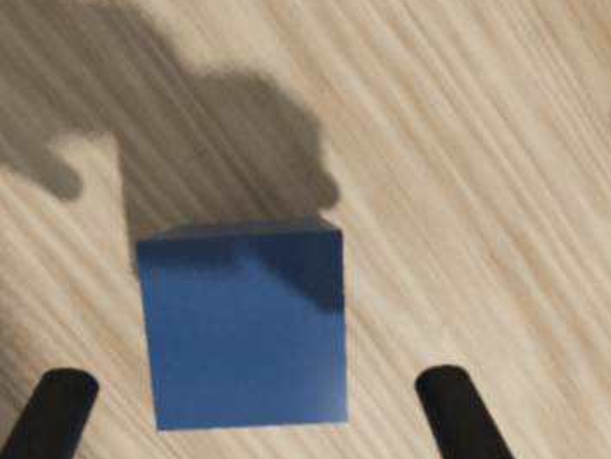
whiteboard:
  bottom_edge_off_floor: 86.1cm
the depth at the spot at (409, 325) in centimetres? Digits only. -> 17.6
